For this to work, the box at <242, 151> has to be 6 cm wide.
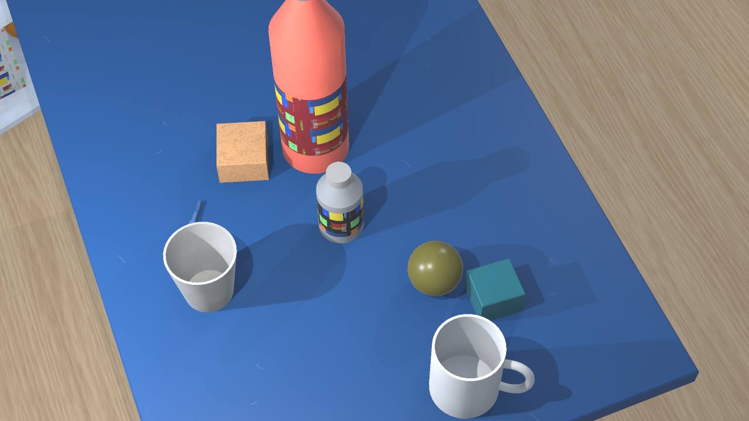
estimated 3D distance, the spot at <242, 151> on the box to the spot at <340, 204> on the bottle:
17 cm
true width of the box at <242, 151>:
7 cm
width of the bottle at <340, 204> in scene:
5 cm
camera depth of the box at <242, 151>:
157 cm
